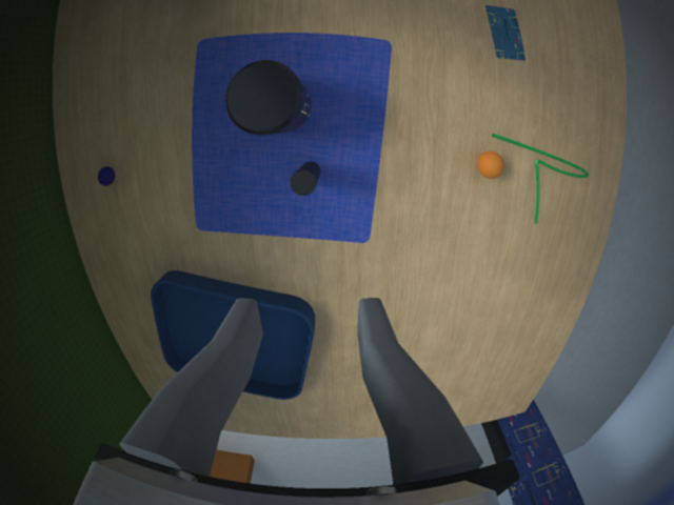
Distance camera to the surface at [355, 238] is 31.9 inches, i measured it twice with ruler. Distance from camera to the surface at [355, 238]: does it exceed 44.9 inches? no
